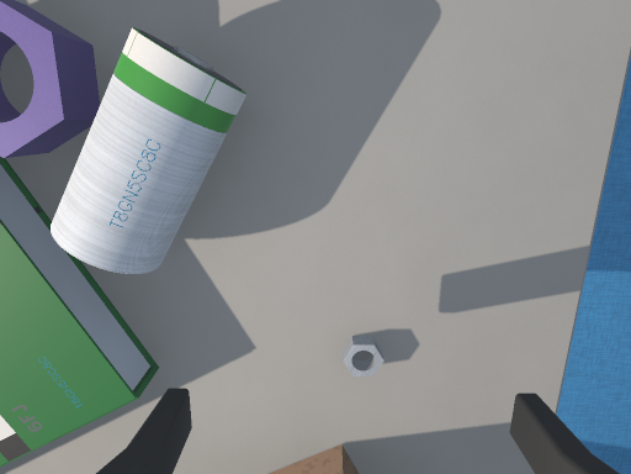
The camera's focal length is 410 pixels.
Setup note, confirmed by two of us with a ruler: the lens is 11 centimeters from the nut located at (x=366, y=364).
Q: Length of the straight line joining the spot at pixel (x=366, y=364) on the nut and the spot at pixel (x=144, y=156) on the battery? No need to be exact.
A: approx. 7 centimeters
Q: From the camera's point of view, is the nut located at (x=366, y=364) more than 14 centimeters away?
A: no
